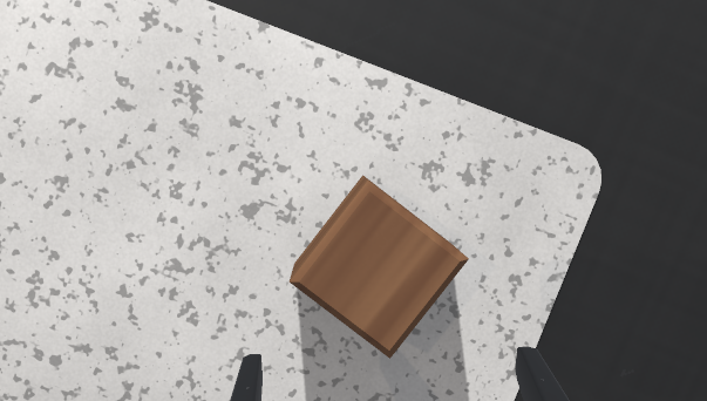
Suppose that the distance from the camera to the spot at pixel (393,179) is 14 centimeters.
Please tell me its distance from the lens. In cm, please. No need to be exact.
14

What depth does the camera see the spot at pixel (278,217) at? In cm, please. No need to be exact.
14

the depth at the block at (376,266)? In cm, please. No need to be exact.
12

